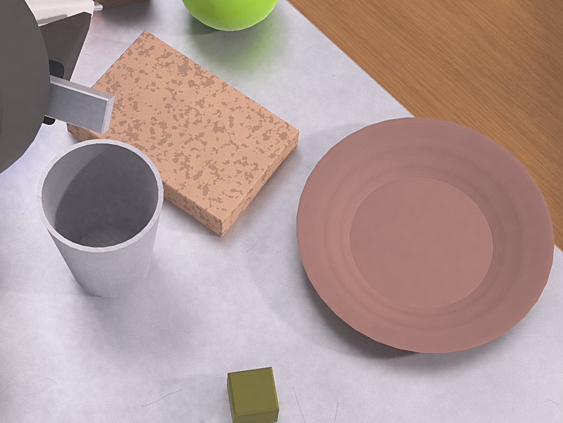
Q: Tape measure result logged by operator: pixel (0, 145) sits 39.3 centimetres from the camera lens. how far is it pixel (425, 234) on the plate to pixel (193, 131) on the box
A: About 17.6 centimetres
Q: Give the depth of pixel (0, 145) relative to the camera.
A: 39.3 centimetres
